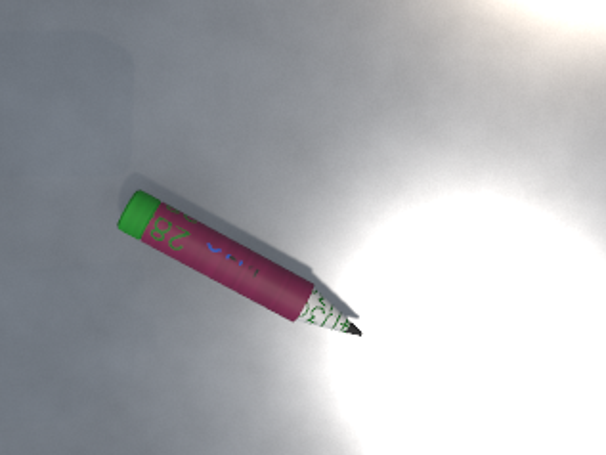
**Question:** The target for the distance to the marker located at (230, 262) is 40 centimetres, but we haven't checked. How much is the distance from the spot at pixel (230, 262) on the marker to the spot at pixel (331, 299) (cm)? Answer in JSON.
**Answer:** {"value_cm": 5}

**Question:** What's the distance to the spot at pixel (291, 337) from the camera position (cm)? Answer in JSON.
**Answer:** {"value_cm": 38}

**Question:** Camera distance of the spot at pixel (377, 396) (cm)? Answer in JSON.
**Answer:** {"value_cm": 39}

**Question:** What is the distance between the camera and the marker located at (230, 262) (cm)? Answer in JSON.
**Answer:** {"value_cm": 36}

